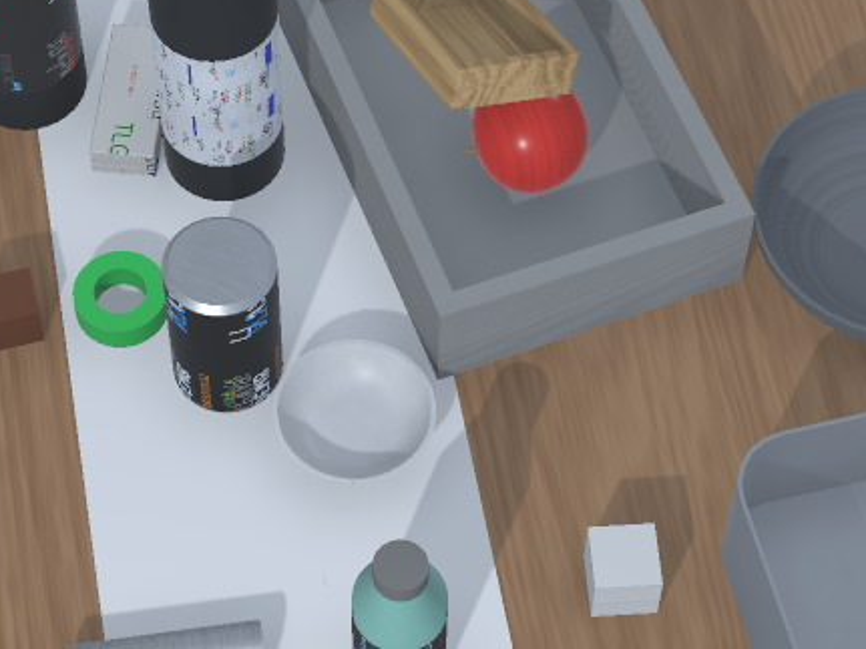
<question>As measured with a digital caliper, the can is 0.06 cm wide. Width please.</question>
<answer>That 0.06 cm doesn't fit this picture. I'd estimate 0.06 m.</answer>
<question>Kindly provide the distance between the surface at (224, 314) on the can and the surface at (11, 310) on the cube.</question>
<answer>0.17 m</answer>
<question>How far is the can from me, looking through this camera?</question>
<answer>1.61 m</answer>
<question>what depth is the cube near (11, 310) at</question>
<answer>1.71 m</answer>
